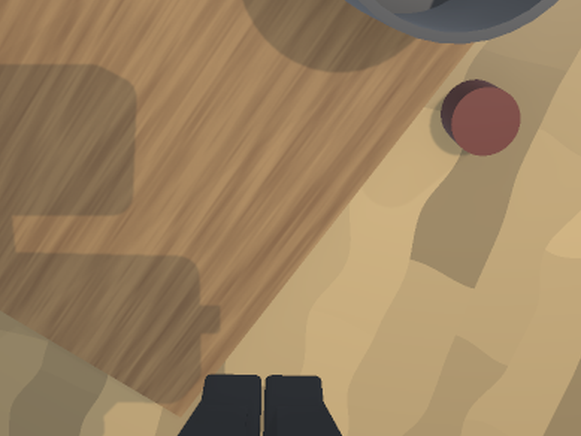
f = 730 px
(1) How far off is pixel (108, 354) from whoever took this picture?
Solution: 34.3 cm.
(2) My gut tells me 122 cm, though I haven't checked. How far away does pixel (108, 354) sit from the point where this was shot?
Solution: 34.3 cm.
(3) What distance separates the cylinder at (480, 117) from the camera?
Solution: 28.8 cm.
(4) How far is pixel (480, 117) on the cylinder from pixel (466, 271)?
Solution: 7.7 cm.
